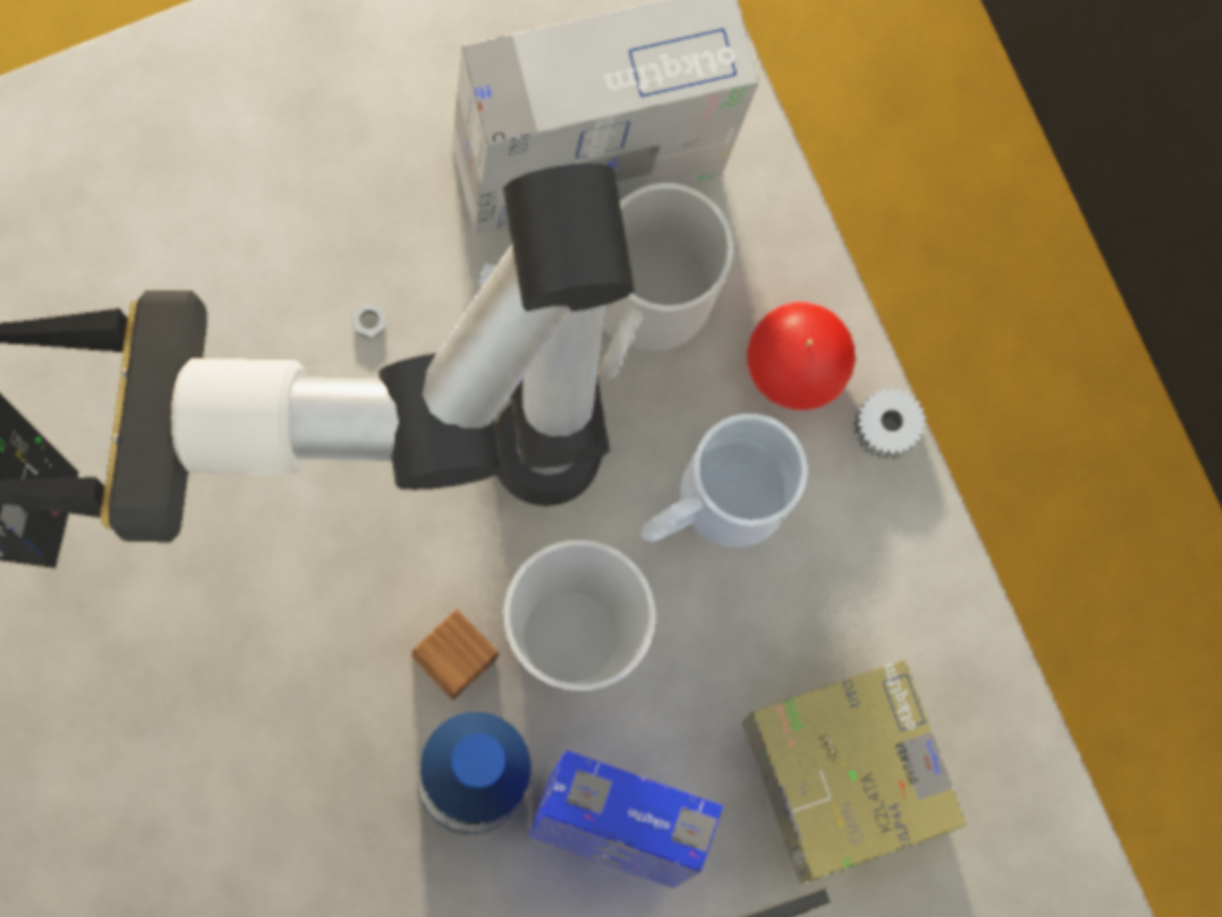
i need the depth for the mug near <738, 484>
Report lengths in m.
2.03 meters.

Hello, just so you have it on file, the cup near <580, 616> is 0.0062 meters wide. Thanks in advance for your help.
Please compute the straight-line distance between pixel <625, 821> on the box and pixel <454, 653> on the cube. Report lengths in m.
0.19 meters.

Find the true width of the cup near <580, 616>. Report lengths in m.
About 0.09 meters, going by the photo. Is 0.0062 meters a typo?

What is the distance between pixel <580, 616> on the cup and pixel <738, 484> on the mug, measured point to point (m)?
0.13 meters.

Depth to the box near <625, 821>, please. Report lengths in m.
1.82 meters.

